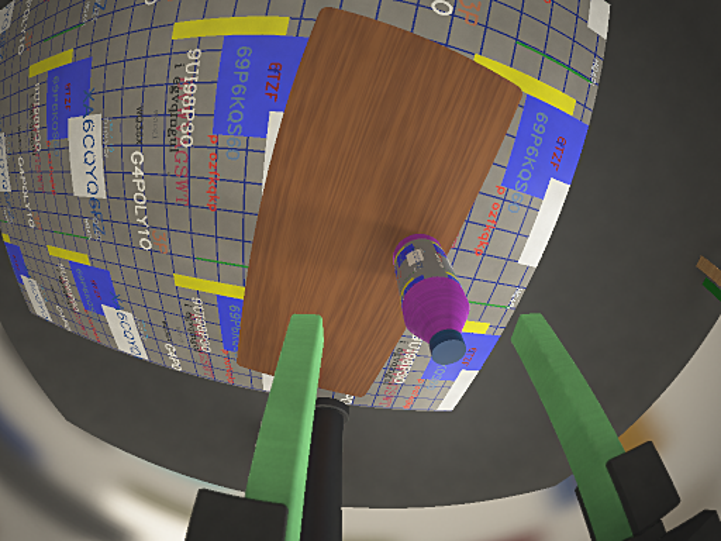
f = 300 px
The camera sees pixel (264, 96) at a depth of 277 millimetres.
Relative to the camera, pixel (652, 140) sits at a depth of 962 millimetres.
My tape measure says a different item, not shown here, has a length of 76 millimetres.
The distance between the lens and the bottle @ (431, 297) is 257 millimetres.
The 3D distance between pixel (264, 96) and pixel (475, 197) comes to 269 millimetres.
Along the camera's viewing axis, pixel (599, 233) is 1262 millimetres out.
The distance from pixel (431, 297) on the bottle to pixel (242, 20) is 352 millimetres.
